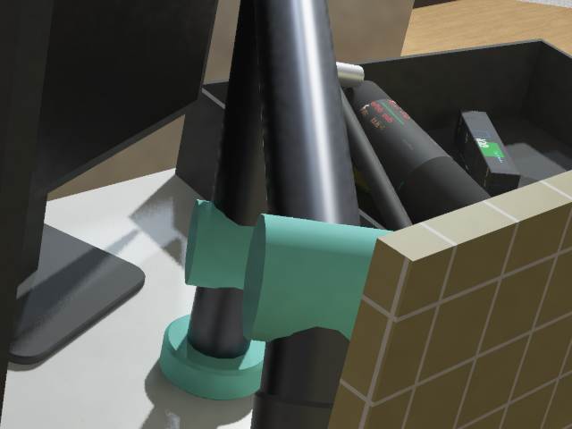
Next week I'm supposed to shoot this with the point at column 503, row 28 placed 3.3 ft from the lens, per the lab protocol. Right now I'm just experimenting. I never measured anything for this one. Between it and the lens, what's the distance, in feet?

Estimated at 14.3 ft.

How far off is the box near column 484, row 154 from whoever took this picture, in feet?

The camera is 6 ft from the box near column 484, row 154.

